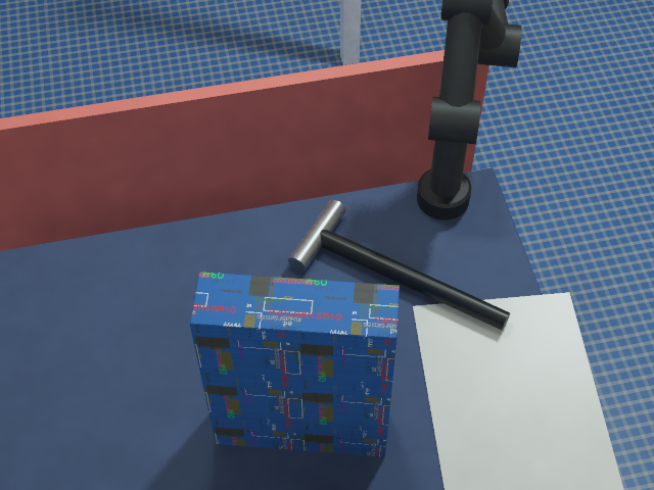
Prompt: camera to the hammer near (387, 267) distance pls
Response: 1.37 metres

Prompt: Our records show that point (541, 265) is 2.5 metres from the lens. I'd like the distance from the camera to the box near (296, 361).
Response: 1.072 metres

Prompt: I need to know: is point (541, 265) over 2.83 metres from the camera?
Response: no

